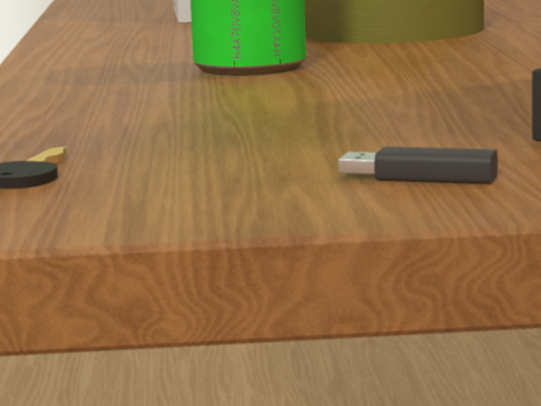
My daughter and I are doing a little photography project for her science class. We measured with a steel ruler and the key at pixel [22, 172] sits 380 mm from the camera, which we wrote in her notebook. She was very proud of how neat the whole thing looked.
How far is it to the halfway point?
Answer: 190 mm.
